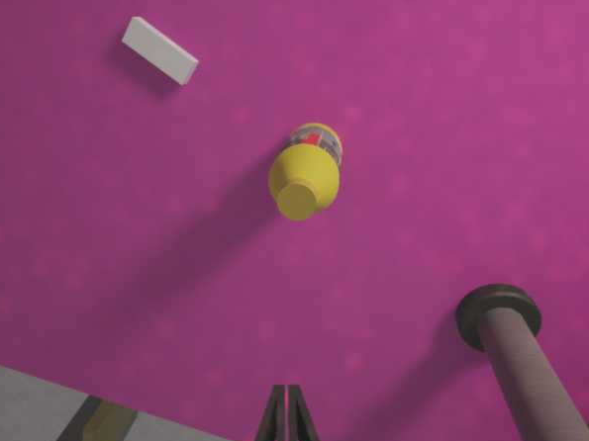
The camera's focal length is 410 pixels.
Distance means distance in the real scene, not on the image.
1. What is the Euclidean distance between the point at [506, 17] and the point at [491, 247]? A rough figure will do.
23 cm
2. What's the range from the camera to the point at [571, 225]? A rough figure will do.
43 cm
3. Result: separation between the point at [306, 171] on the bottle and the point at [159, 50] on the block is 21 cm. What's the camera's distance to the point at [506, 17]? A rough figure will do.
37 cm
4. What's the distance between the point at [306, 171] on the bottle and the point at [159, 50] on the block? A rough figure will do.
21 cm
